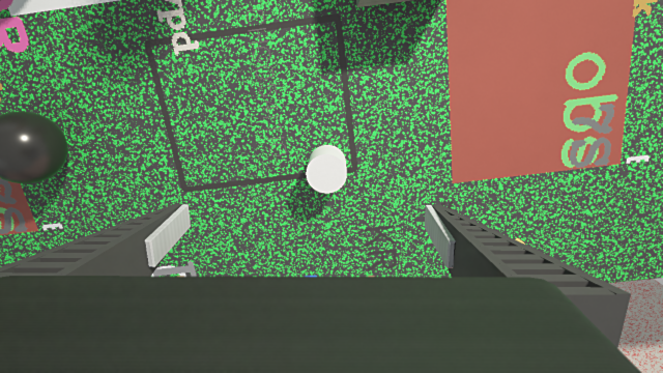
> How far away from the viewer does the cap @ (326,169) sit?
22.4 cm
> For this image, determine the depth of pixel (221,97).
23.5 cm
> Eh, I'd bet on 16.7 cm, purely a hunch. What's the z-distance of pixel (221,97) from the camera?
23.5 cm
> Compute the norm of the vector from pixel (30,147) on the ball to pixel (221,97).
10 cm
